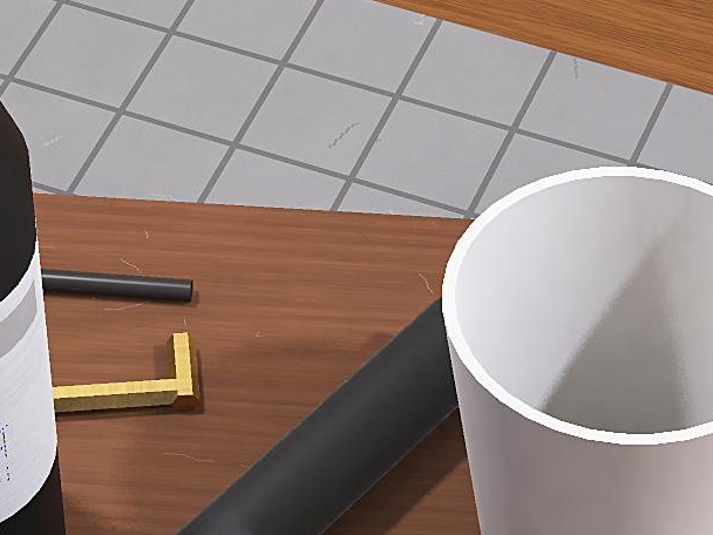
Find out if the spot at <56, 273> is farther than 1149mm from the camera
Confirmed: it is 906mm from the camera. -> no
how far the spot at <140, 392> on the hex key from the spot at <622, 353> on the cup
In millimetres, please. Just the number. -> 129
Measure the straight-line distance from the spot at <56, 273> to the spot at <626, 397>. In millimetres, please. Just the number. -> 163
